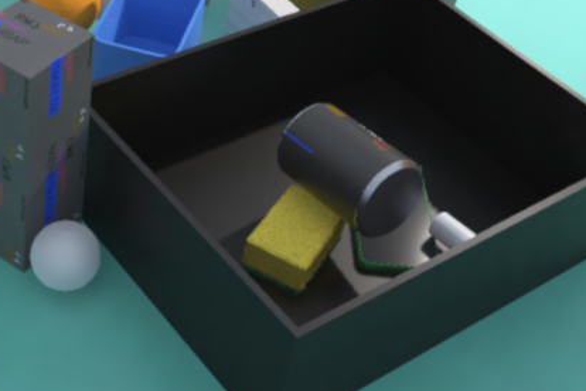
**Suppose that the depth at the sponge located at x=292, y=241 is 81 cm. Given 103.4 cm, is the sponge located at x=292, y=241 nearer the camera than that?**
Yes.

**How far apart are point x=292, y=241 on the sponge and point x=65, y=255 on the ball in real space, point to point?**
16.3 cm.

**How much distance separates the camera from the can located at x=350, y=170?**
79.2 cm.

